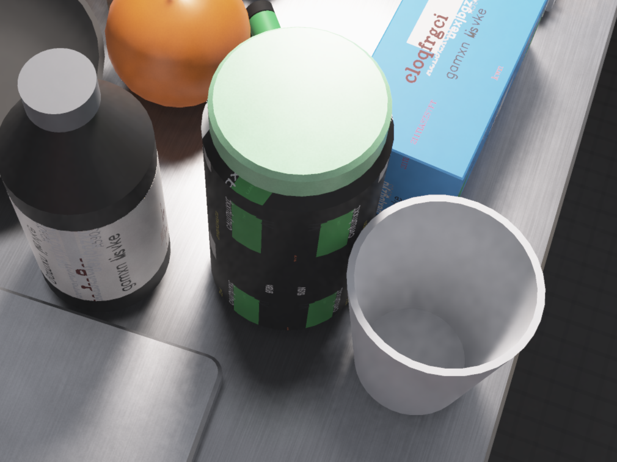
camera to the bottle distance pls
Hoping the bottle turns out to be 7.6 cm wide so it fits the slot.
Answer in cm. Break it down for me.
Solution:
True span ≈ 6.5 cm
Endpoints: (14, 208), (156, 149)
Span in pixels = sqrt((156 - 14)^2 + (208 - 149)^2) = 154 px
Focal length ≈ 1050 px
Distance = focal length * true span / span in pixels = 1050 * 6.5 / 154 = 44.3 cm
